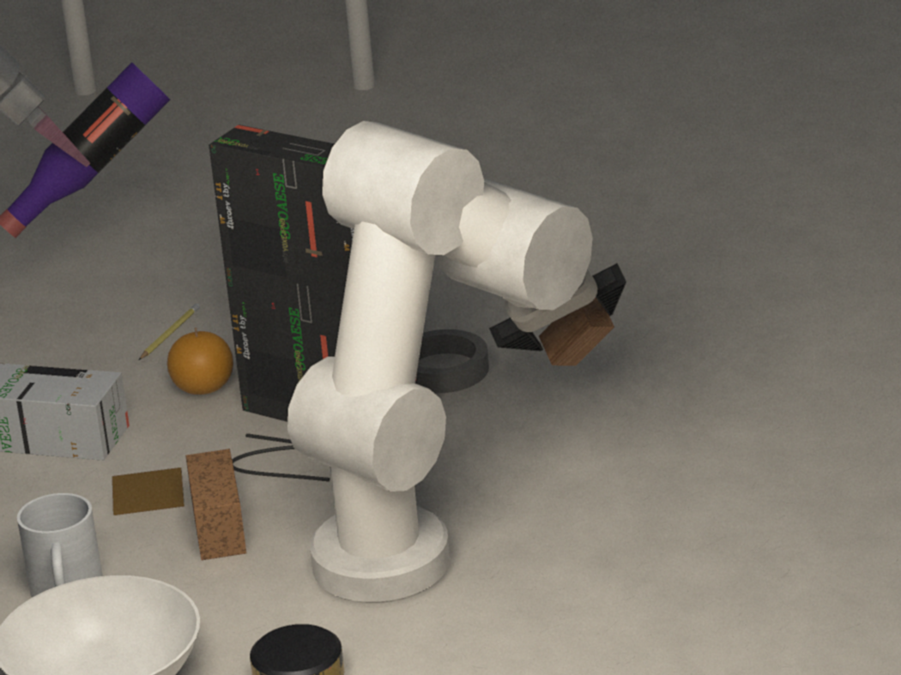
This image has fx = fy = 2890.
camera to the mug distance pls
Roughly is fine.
approx. 2.8 meters
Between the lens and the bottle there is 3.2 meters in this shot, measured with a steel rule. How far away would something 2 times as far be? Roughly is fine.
6.4 meters
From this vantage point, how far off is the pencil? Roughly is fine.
approx. 3.3 meters
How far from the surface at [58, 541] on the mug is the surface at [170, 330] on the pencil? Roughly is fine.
approx. 0.5 meters
